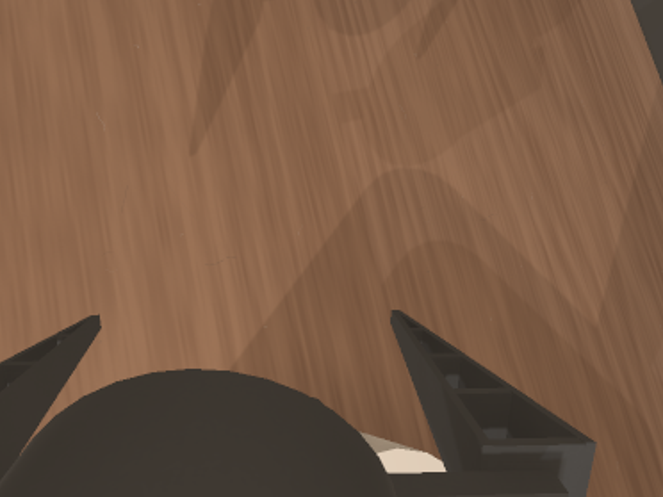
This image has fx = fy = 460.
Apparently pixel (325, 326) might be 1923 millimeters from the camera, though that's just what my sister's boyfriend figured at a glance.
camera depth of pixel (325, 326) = 222 millimeters.
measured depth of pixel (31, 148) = 179 millimeters.
